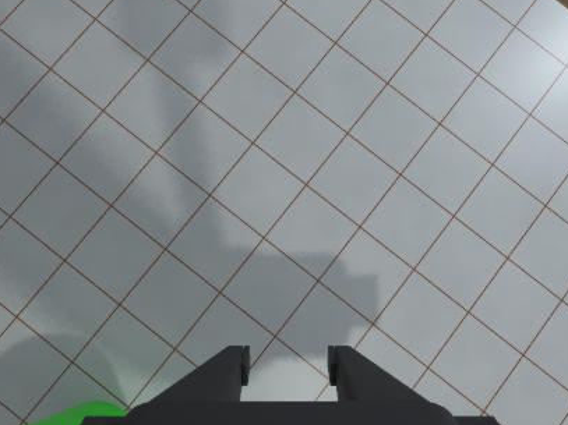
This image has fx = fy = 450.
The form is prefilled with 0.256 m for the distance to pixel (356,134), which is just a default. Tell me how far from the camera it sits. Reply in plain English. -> About 0.271 m from the camera.
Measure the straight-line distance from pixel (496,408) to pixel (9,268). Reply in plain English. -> Estimated: 0.287 m.
